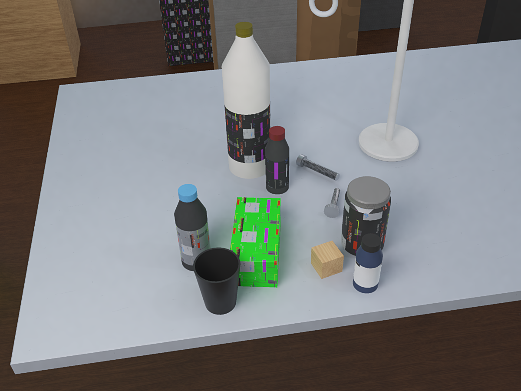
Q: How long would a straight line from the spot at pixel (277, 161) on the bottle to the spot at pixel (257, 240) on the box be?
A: roughly 7.6 inches
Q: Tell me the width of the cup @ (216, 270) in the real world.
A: roughly 2.5 inches
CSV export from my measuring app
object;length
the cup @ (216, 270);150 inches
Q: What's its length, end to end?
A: About 4.1 inches, going by the photo. Is 150 inches a typo?
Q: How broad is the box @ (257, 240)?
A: 3.2 inches, roughly.
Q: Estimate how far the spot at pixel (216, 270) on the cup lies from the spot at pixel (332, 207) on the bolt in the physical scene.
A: About 10.4 inches apart.
